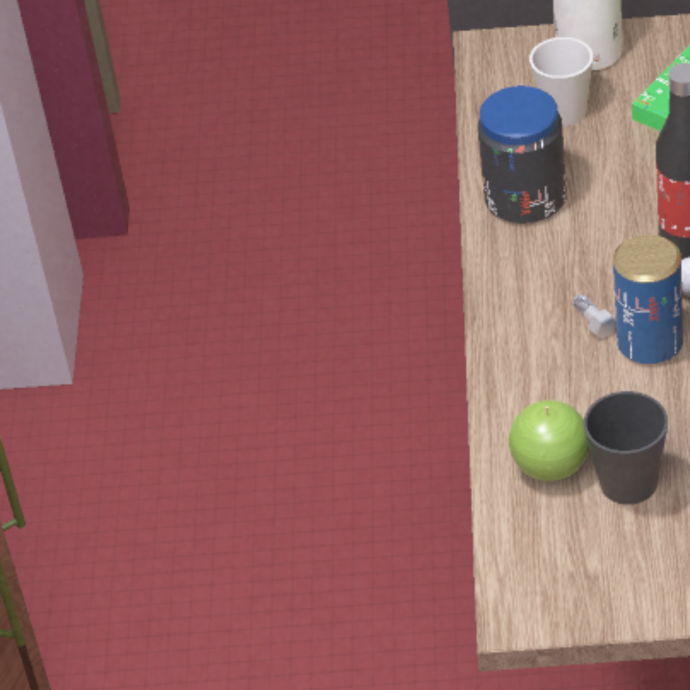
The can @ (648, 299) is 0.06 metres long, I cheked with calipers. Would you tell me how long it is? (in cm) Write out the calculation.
Physical size ≈ 6.0 cm (from the question)
There's nothing to calculate: the length is 6.0 cm.
